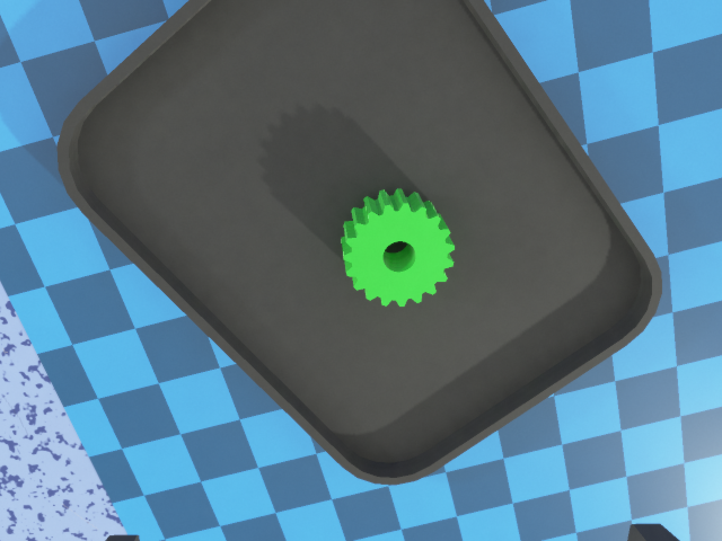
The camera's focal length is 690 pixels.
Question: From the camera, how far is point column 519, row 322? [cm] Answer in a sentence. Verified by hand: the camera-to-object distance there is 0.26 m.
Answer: The distance from the camera to point column 519, row 322 is 26 cm.

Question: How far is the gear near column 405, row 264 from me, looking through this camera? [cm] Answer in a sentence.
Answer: The gear near column 405, row 264 sits 23.4 cm from the camera.

